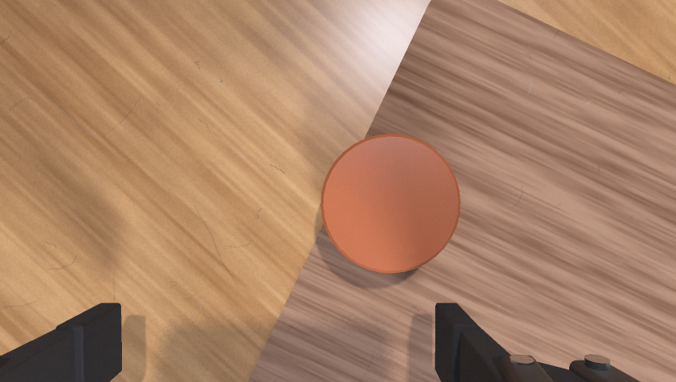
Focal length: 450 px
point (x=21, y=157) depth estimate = 168 mm
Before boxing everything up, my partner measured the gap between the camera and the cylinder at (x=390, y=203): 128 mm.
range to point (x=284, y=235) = 157 mm
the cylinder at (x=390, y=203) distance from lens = 128 mm
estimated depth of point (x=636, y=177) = 154 mm
